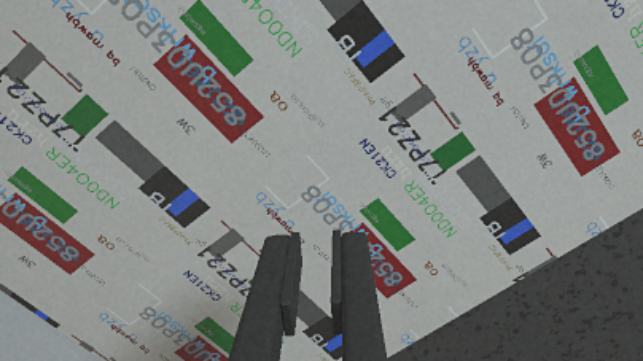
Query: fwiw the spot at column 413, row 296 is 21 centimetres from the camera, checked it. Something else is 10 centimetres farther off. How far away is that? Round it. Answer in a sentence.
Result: Going by the figure you gave, it's 31 centimetres.
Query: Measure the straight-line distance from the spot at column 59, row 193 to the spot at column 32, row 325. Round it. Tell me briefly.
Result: 7 centimetres
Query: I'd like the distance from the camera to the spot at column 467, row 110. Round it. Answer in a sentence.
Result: The camera is 17 centimetres from the spot at column 467, row 110.
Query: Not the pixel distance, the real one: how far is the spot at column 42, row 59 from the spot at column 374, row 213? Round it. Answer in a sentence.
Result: I get 12 centimetres.
